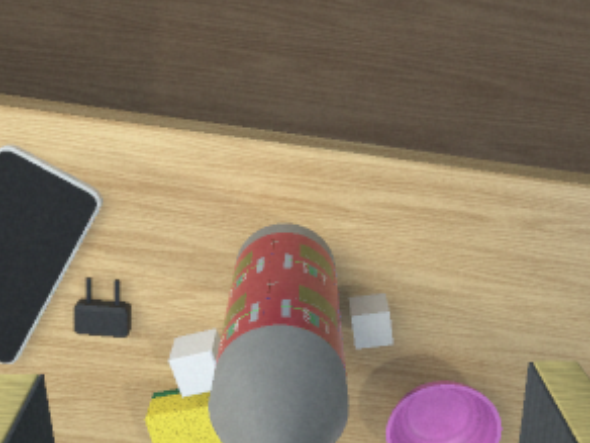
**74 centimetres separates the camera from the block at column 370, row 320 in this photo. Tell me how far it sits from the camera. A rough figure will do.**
74 centimetres

